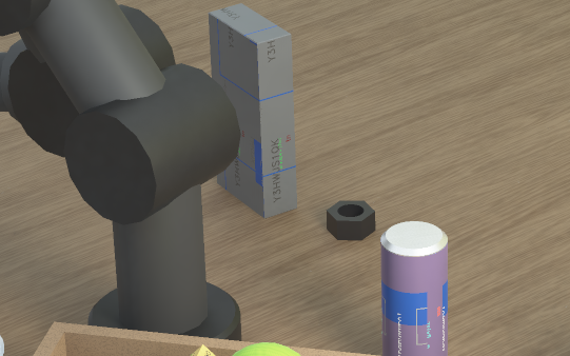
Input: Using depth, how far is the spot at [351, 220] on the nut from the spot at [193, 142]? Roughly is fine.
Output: About 31cm
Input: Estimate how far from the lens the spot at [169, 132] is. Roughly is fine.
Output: About 185cm
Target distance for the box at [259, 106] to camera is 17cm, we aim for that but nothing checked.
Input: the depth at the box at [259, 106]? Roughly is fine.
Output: About 213cm
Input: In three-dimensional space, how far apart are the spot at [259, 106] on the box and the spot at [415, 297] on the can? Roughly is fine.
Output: About 33cm
